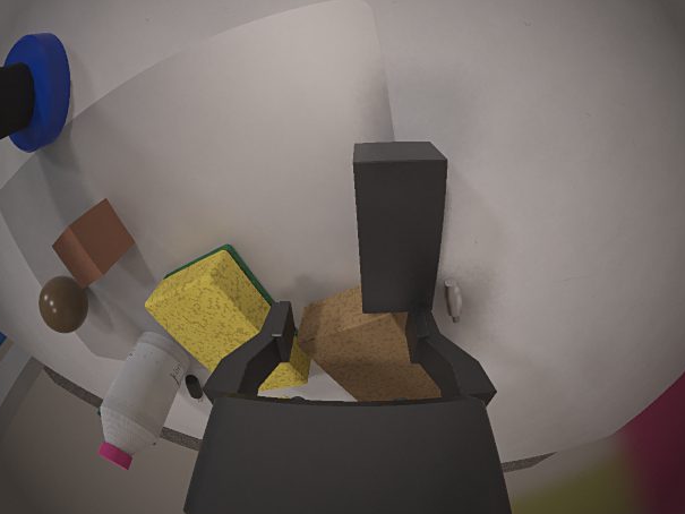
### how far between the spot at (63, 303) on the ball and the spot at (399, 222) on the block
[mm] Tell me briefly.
284 mm

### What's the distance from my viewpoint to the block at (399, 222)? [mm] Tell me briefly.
Roughly 122 mm.

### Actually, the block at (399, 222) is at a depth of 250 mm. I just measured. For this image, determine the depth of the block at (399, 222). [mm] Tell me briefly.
The depth is 250 mm.

